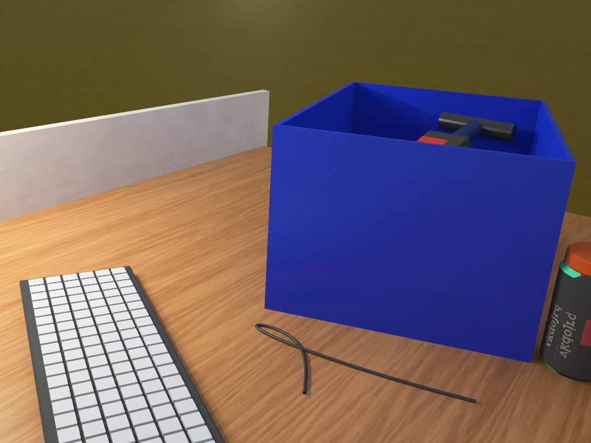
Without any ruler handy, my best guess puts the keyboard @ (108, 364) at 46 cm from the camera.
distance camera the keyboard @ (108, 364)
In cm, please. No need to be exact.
58 cm
